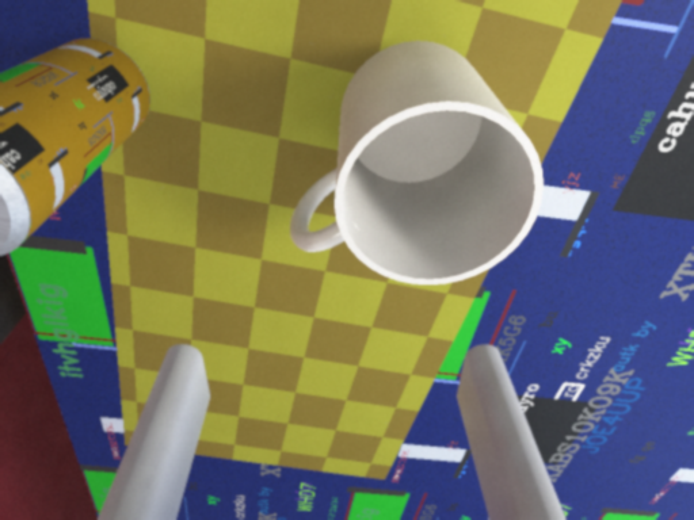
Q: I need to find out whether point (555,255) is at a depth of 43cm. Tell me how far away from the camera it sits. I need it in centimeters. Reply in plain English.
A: Seen from the camera, point (555,255) lies at a depth of 33.8cm.
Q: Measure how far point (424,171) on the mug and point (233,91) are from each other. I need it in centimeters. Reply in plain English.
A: Taking depth into account, point (424,171) on the mug and point (233,91) are 12.2cm apart.
